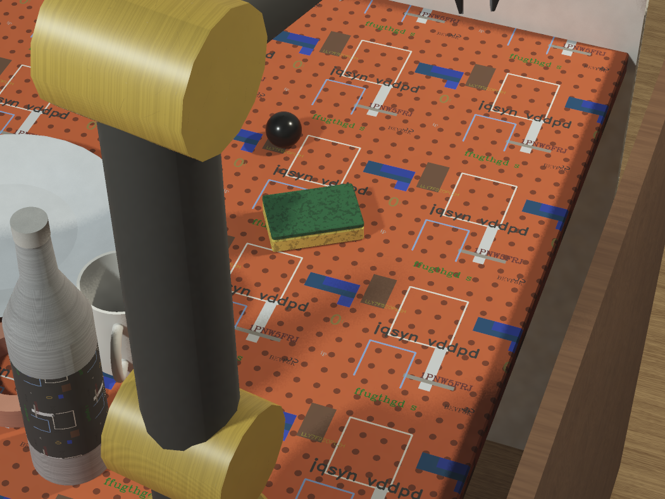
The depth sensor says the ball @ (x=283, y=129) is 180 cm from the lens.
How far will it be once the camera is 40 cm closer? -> 140 cm
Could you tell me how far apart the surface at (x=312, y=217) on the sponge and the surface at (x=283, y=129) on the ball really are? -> 13.2 cm
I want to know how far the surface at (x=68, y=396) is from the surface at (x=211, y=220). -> 36.6 cm
